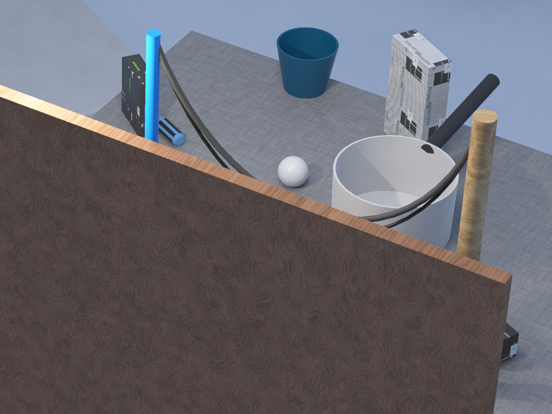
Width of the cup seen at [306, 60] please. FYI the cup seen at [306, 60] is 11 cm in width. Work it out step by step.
True size = 11.0 cm (as stated)
Answer: 11.0 cm
